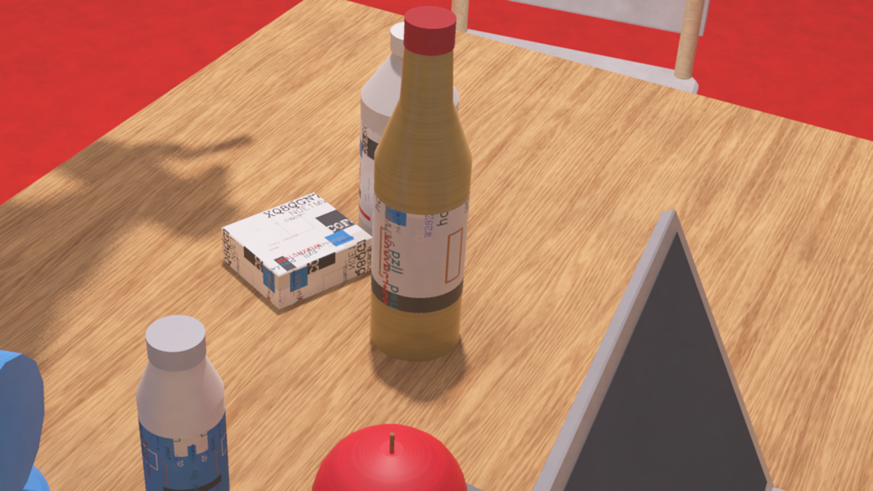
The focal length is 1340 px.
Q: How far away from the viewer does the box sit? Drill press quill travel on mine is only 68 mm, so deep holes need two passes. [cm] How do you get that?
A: True size ≈ 9.0 cm
Opposite edges: (238, 273), (359, 226)
Size in pixels = √((359 - 238)² + (273 - 226)²) = 130 px
Distance from the camera = focal length · true size / size in pixels = 1340 · 9.0 / 130 = 92.8 cm
